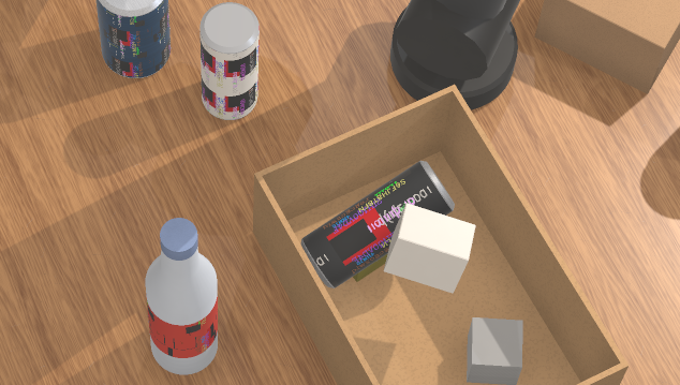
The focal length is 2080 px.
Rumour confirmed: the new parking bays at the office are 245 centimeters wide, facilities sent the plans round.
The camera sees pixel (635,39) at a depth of 193 centimeters.
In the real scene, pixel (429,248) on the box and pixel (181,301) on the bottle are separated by 22 centimeters, point to point.
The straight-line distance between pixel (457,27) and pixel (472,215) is 18 centimeters.
